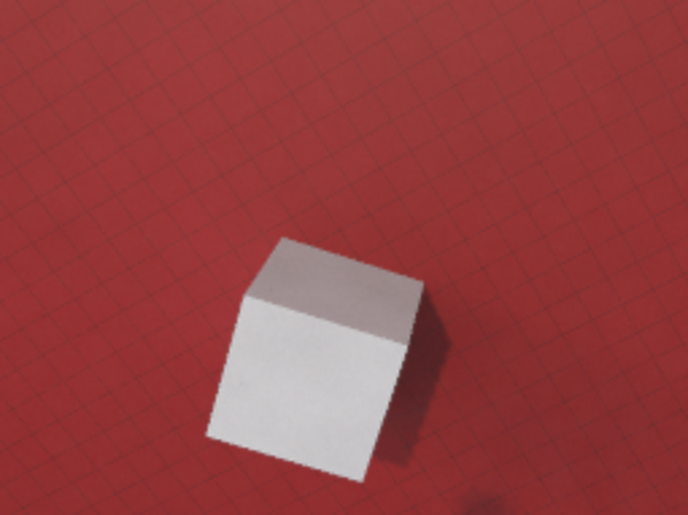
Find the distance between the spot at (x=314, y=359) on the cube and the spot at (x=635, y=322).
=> I get 8.8 centimetres.
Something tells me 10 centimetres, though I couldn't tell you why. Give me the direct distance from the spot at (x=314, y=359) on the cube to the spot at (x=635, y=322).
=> Approximately 8.8 centimetres.
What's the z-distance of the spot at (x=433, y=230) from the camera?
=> 27.6 centimetres, roughly.
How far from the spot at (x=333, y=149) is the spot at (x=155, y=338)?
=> Close to 7.4 centimetres.
